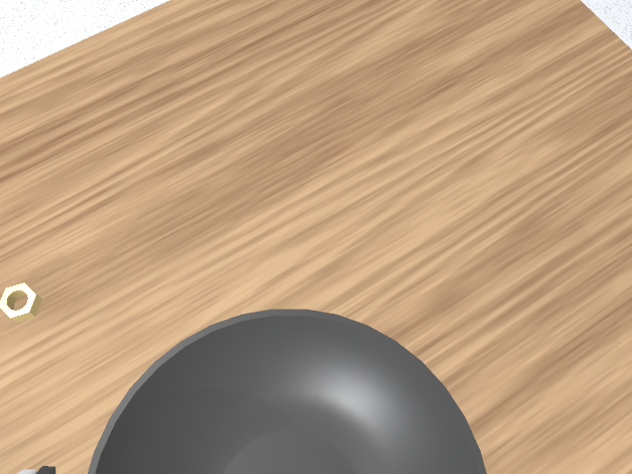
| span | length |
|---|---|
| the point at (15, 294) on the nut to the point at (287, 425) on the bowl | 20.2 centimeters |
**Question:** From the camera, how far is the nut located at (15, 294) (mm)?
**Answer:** The camera is 411 mm from the nut located at (15, 294).

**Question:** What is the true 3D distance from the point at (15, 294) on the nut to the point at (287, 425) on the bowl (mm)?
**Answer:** Straight line: 202 mm.

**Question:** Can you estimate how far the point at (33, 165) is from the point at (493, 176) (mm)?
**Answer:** Straight line: 343 mm.

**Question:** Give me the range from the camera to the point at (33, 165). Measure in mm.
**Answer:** The camera is 456 mm from the point at (33, 165).

